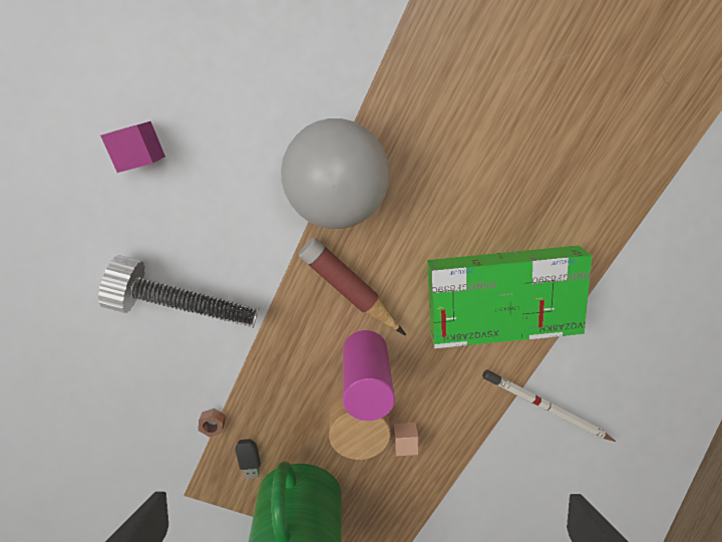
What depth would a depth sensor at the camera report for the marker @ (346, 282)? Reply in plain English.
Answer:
Somewhere near 0.35 m.
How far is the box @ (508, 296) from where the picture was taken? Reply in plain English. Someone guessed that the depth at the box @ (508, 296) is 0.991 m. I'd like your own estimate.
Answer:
The depth is 0.354 m.
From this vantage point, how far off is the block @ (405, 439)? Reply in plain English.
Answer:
The depth is 0.405 m.
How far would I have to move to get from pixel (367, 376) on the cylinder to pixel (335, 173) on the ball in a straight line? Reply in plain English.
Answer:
They're about 0.138 m apart.
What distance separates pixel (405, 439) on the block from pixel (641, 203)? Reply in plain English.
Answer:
Roughly 0.254 m.
